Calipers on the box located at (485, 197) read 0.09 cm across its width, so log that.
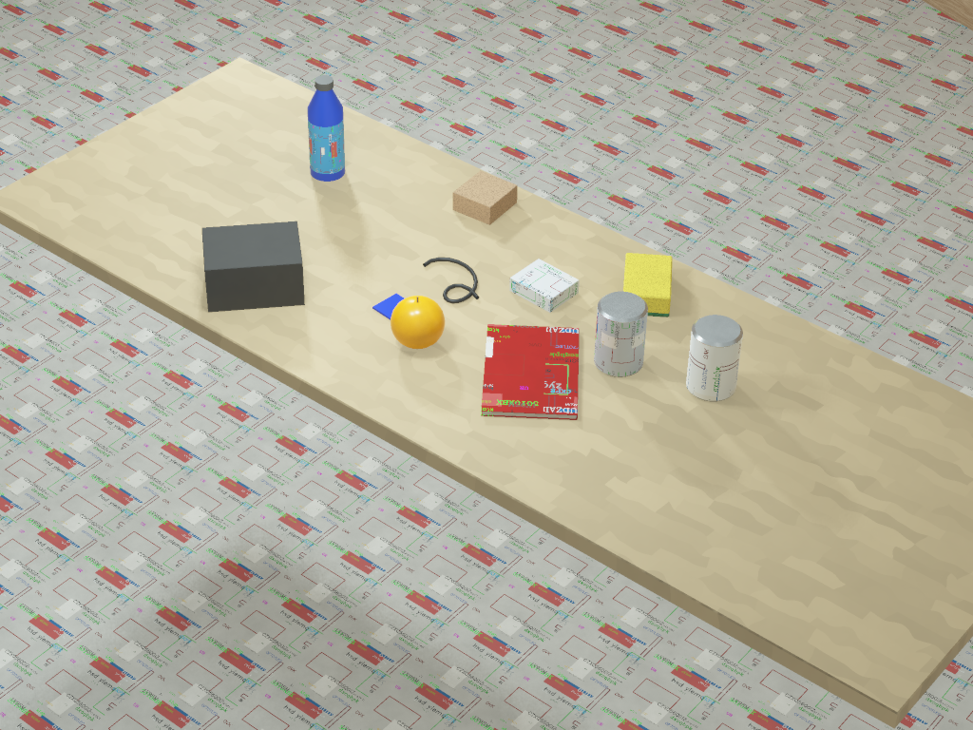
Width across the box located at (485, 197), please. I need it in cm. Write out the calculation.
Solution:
0.09 cm can't be right, so I'll go by the picture.
Depth: about 328.6 cm
Edges: (459, 187), (510, 207)
Span in the image = sqrt((510 - 459)^2 + (207 - 187)^2) = 55 px
Focal length: about 2000 px
True span = depth * span in the image / focal length = 328.6 * 55 / 2000 = 9.0 cm
